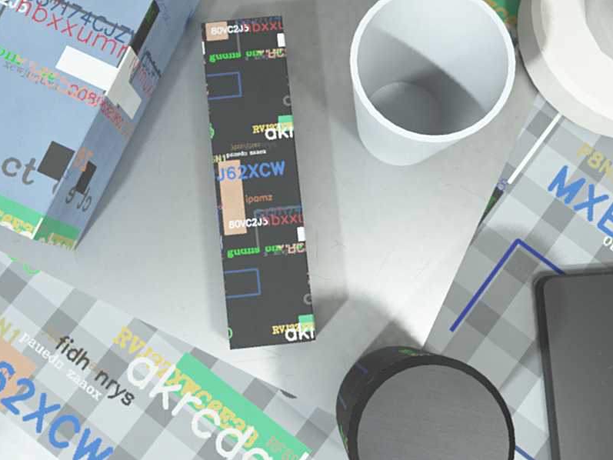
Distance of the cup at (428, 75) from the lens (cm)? 41.7
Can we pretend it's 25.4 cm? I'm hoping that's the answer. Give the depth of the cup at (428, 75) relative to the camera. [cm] 41.7
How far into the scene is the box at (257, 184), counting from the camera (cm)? 39.1
